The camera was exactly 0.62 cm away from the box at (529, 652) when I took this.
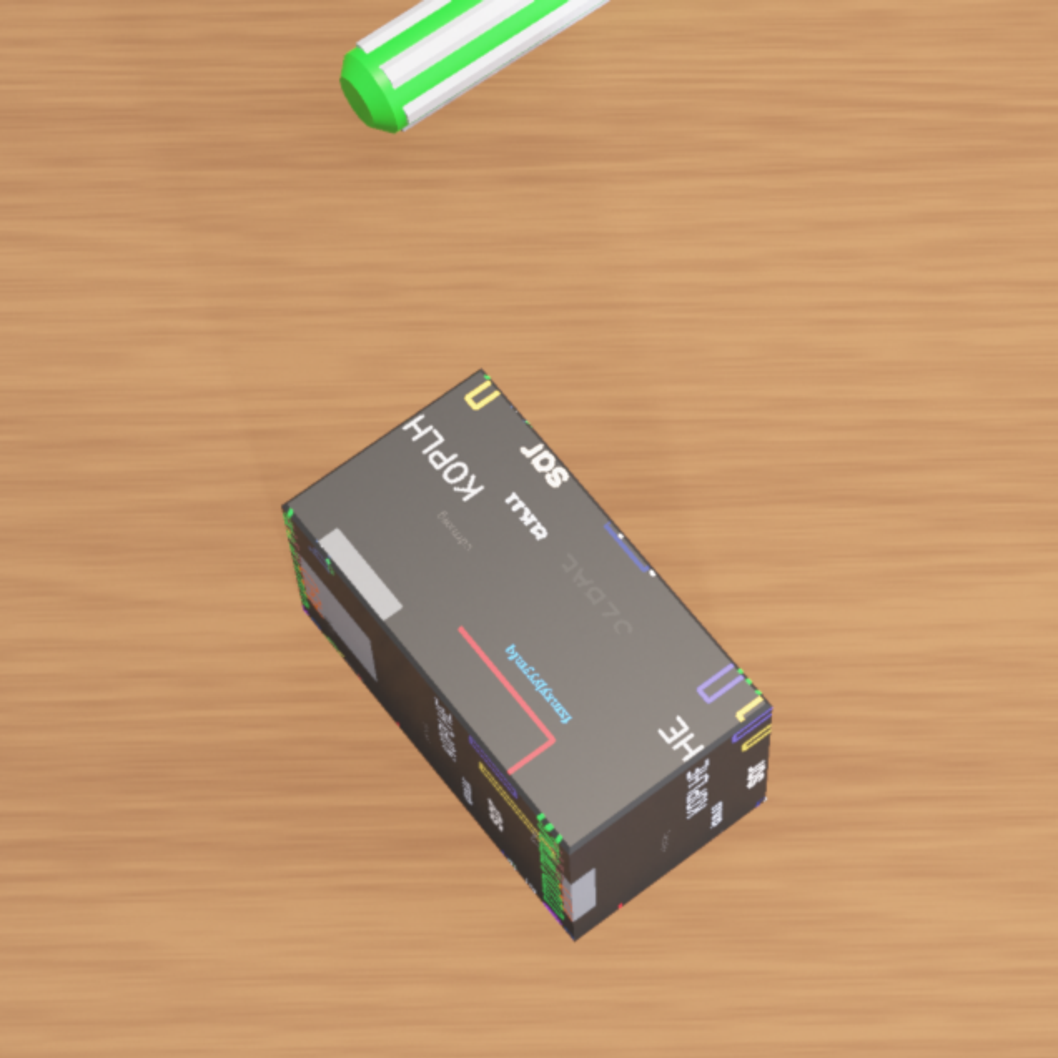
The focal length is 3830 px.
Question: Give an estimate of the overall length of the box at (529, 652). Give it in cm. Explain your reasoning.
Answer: 0.62 cm can't be right, so I'll go by the picture.
Distance ≈ 62.1 cm
Opposite edges: (366, 448), (695, 850)
Size in the image = √((695 − 366)² + (850 − 448)²) = 519 px
Physical size = distance × size in the image / focal length = 62.1 × 519 / 3830 = 8.4 cm
